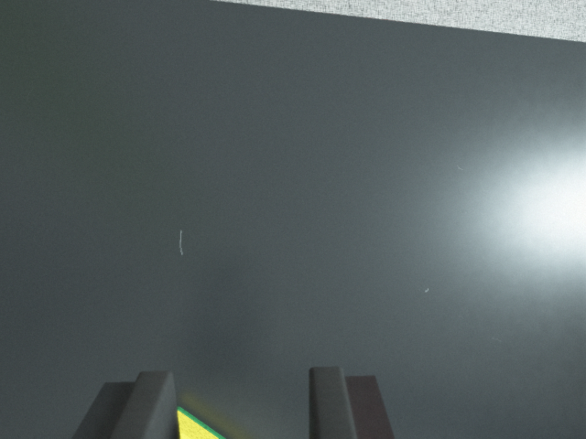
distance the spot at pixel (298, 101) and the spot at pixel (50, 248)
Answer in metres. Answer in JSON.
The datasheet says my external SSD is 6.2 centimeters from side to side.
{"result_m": 0.169}
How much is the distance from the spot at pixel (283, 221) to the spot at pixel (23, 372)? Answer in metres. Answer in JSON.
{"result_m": 0.162}
